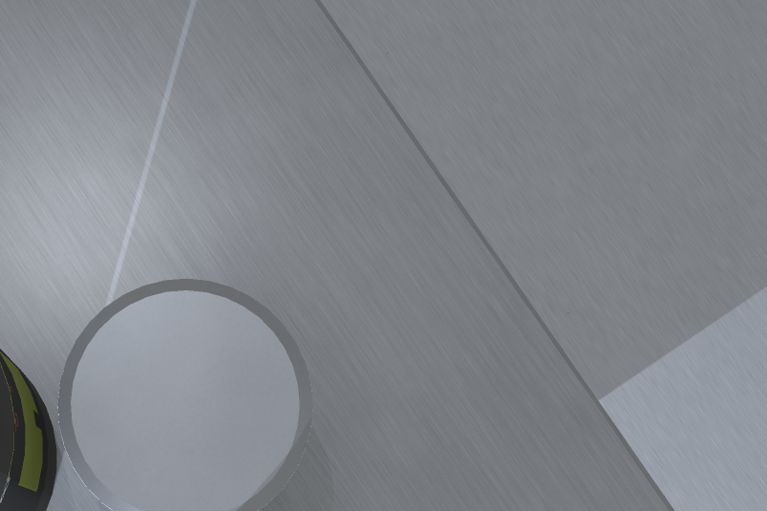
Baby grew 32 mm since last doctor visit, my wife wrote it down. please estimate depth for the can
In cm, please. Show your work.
Actual span ≈ 7.3 cm
Edges: (95, 495), (274, 316)
Span in pixels = √((274 − 95)² + (495 − 316)²) = 253 px
Focal length ≈ 2010 px
Distance = focal length × actual span / span in pixels = 2010 × 7.3 / 253 = 58.0 cm
